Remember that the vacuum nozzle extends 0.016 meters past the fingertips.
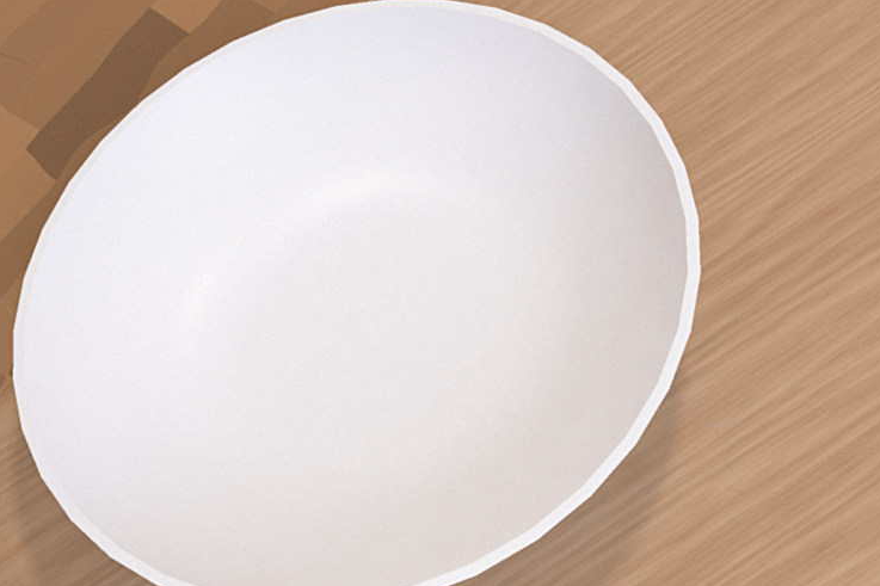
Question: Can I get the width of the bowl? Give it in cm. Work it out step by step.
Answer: Depth ≈ 40.7 cm
Edges: (47, 483), (666, 130)
Span in pixels = √((666 − 47)² + (483 − 130)²) = 713 px
Focal length ≈ 1580 px
Physical span = depth × span in pixels ÷ focal length = 40.7 × 713 ÷ 1580 = 18.4 cm
